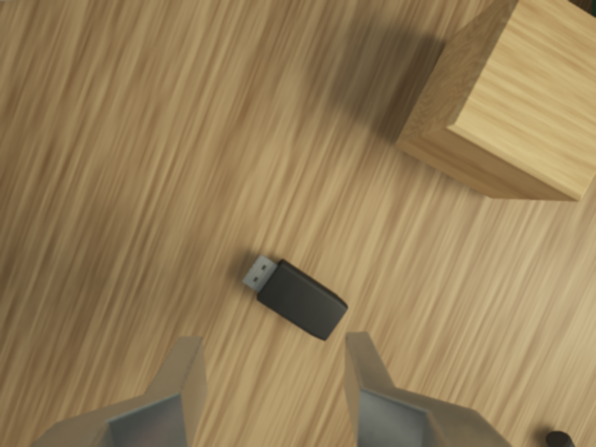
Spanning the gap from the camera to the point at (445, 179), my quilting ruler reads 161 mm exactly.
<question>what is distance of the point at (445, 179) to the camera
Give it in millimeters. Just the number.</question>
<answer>161</answer>
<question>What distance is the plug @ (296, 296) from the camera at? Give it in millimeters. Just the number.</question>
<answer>151</answer>
